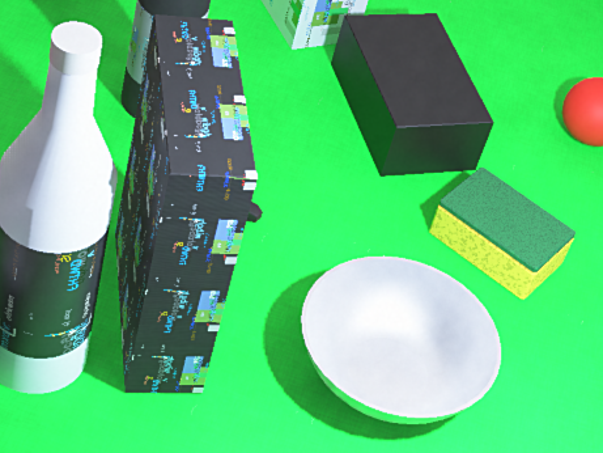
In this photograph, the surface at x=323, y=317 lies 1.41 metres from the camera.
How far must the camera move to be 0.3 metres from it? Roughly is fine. That would be 1.11 metres.
